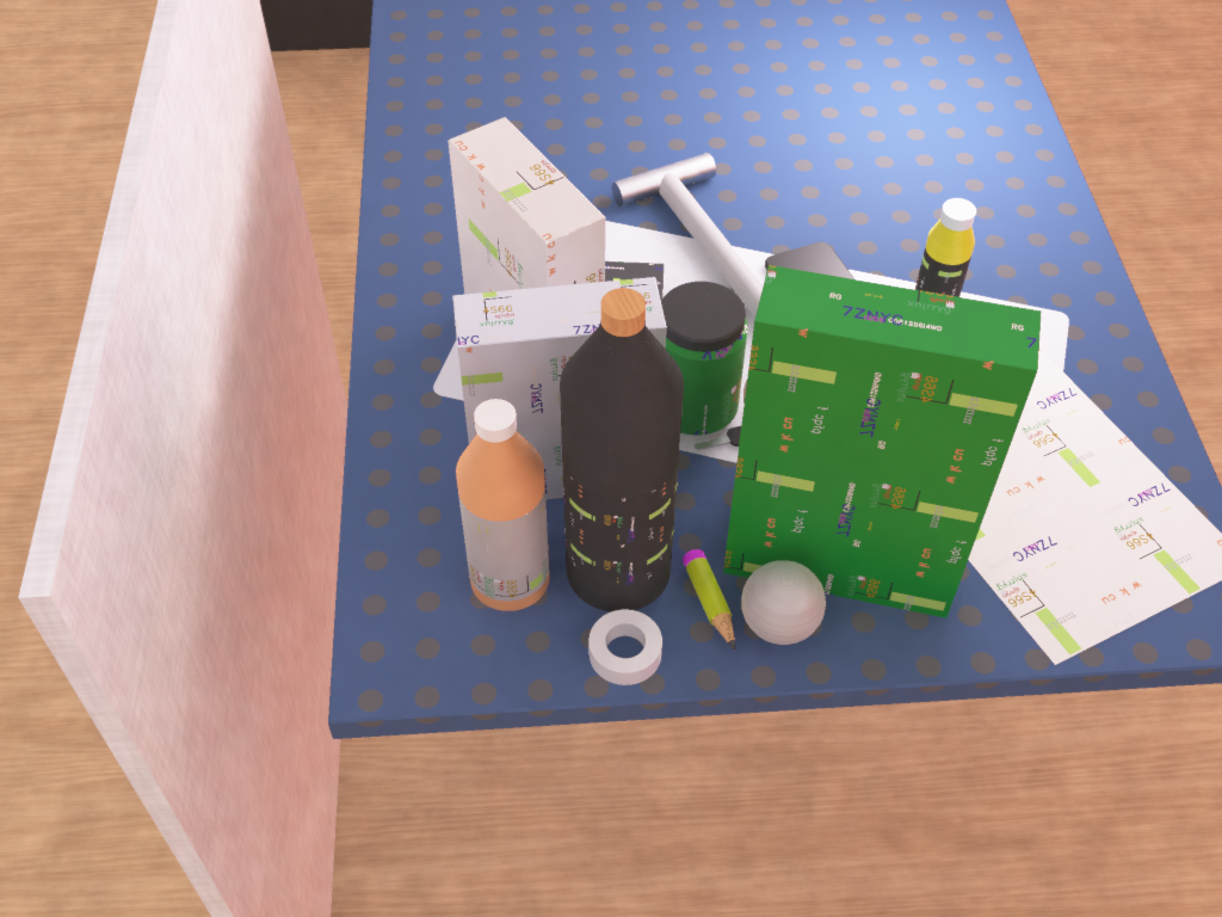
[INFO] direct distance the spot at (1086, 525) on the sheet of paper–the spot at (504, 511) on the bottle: 52 centimeters
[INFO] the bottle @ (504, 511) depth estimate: 102 centimeters
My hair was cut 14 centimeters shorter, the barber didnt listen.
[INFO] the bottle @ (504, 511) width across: 6 centimeters
